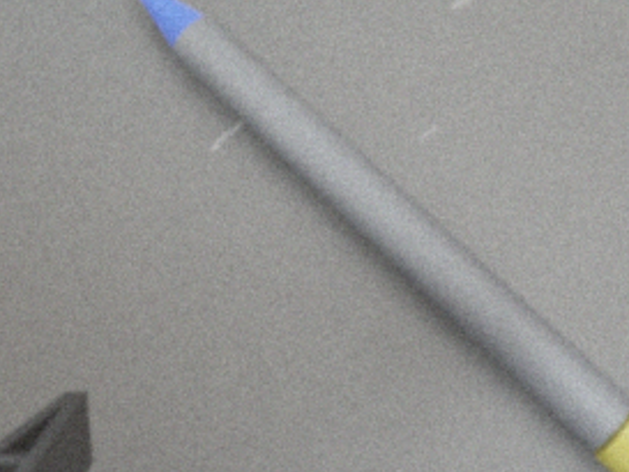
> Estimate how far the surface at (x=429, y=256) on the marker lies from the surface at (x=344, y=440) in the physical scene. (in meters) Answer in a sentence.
The distance is about 0.033 m.
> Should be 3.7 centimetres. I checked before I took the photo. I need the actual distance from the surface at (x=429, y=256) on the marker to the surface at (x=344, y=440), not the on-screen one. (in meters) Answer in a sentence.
It's 0.037 m, as stated.
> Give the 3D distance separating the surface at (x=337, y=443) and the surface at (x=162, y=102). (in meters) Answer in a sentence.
It comes to 0.08 m.
